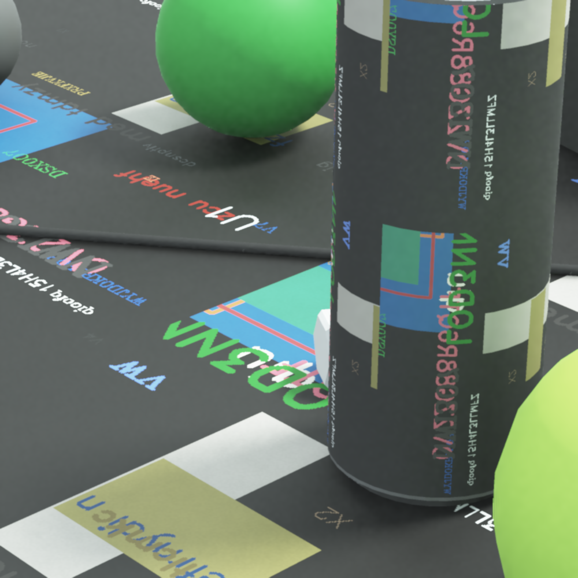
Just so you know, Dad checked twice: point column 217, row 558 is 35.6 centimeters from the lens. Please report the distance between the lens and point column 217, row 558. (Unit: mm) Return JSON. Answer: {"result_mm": 356}
